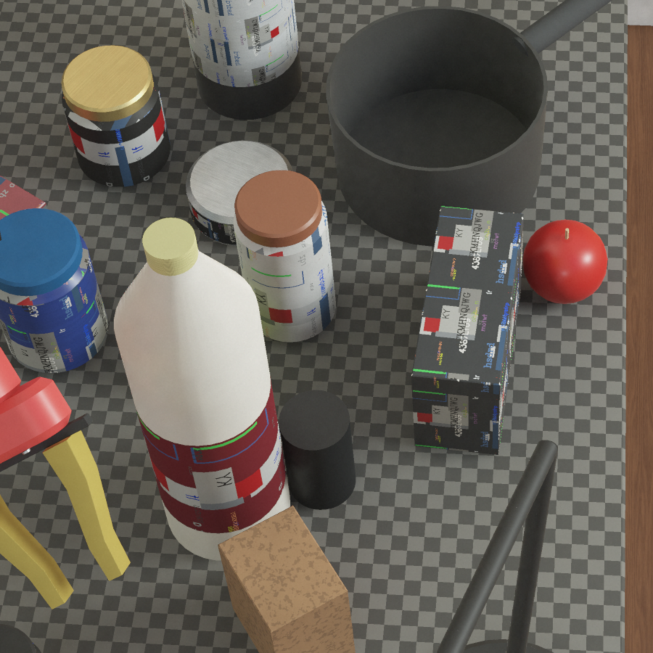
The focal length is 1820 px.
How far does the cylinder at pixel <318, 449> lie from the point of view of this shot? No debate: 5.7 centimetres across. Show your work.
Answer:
Actual span: about 5.7 cm (from the question)
Endpoints: (284, 455), (352, 444)
Span in the image = sqrt((352 - 284)^2 + (455 - 444)^2) = 69 px
Depth = focal length * actual span / span in the image = 1820 * 5.7 / 69 = 150.3 cm
